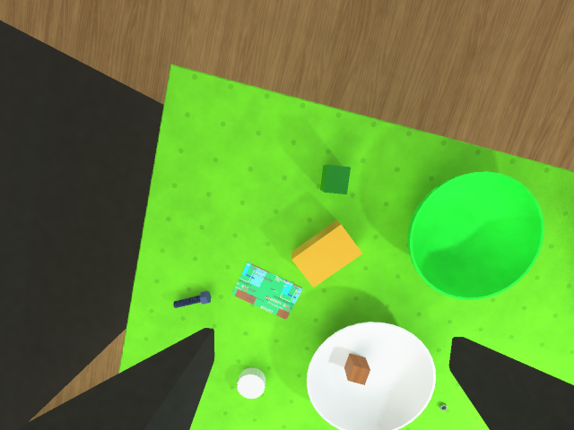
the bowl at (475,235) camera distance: 355 mm
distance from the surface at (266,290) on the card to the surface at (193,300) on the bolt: 101 mm
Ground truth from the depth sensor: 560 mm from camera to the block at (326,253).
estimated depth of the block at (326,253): 560 mm
